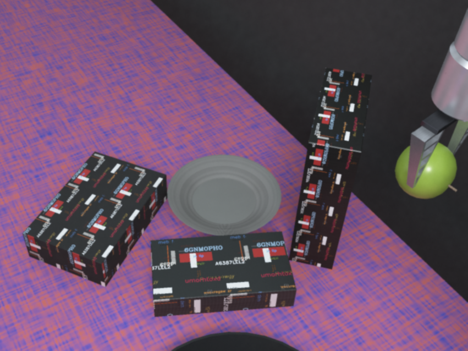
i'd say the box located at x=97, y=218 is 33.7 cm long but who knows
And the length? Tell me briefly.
close to 18.4 cm
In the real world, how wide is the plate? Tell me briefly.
roughly 16.6 cm
